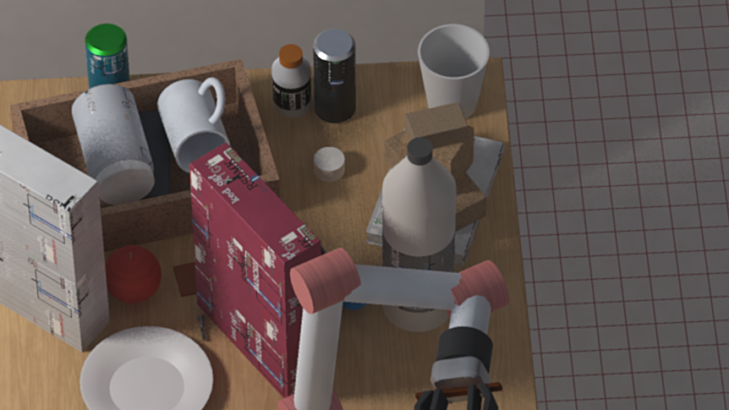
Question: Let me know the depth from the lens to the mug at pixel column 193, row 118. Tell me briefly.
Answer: Maybe 535 cm.

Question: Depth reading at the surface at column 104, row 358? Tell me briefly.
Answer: Somewhere near 526 cm.

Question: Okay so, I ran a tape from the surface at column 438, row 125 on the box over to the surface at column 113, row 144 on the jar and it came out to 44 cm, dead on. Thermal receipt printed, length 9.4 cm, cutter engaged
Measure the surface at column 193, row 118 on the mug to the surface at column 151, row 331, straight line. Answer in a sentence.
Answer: It comes to 30 cm.

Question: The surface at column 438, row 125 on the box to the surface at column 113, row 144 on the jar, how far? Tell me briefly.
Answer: 44 cm

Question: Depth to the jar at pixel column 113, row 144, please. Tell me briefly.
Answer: 582 cm from the camera.

